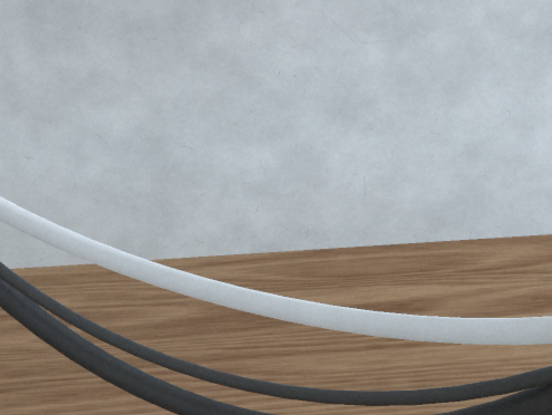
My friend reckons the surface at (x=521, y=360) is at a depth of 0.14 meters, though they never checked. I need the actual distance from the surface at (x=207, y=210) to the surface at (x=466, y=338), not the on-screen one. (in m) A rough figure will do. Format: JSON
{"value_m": 0.68}
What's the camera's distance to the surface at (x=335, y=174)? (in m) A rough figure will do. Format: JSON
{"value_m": 1}
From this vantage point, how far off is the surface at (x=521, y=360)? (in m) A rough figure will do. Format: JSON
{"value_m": 0.74}
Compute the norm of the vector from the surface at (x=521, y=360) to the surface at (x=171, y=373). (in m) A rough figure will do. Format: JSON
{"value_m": 0.25}
